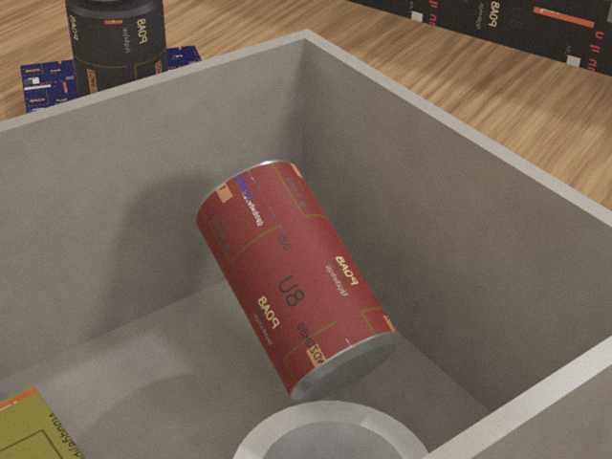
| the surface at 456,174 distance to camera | 48.4 centimeters. |
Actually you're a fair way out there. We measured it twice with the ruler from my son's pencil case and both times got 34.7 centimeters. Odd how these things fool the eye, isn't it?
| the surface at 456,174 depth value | 34.7 centimeters. |
